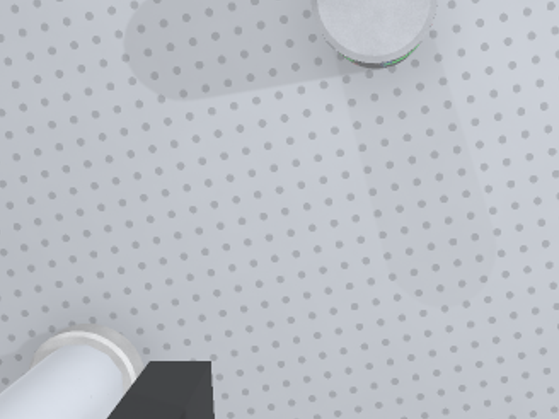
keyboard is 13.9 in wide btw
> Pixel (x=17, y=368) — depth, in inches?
Approximately 22.2 in.
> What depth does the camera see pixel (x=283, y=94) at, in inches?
Approximately 18.9 in.
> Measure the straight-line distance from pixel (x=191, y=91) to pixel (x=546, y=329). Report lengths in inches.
Approximately 13.5 in.
